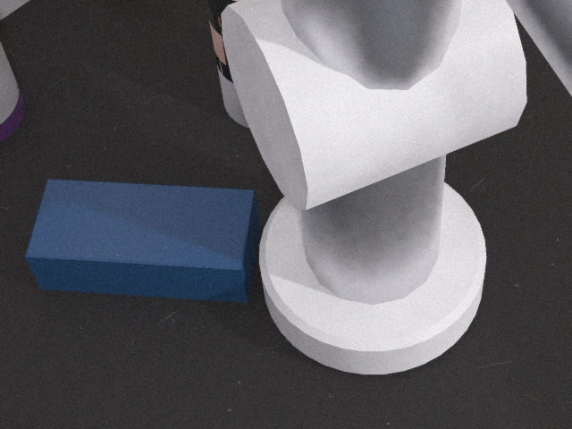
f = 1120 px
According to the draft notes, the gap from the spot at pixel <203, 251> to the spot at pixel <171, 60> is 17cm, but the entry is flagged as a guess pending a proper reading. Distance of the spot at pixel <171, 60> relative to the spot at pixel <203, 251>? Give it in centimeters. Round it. 19cm.
